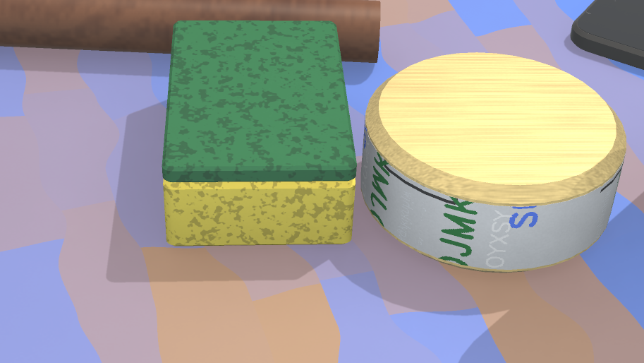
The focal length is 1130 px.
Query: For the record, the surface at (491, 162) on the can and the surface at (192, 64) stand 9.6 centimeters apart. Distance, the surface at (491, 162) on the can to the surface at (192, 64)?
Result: 9.6 centimeters
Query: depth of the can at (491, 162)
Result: 29.9 centimeters
